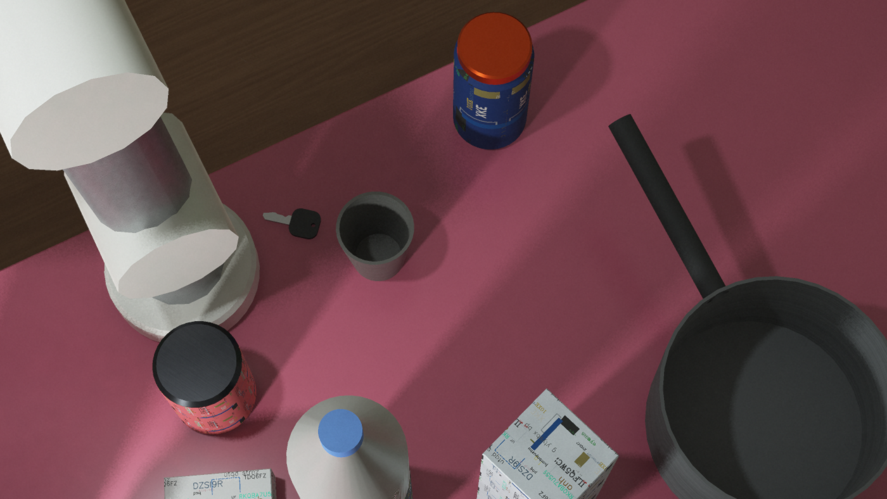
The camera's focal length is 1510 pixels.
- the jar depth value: 4.2 feet
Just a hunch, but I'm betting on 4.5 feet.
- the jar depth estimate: 4.2 feet
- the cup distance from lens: 4.6 feet
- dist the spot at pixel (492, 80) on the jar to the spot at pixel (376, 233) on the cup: 0.7 feet
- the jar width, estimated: 0.2 feet
